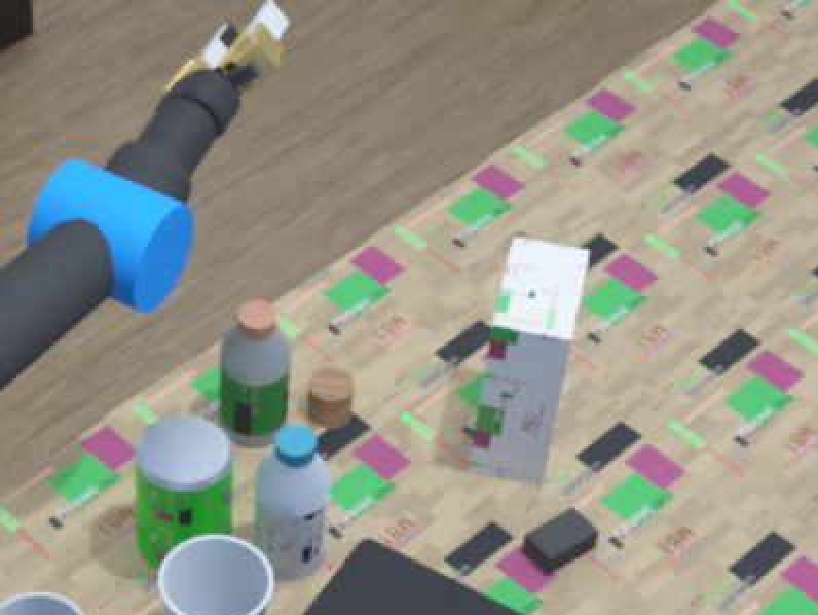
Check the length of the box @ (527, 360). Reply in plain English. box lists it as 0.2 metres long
The true length of the box @ (527, 360), not its pixel size, is 0.2 metres.
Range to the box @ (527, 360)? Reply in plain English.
In camera coordinates, the box @ (527, 360) has a depth of 1.7 metres.
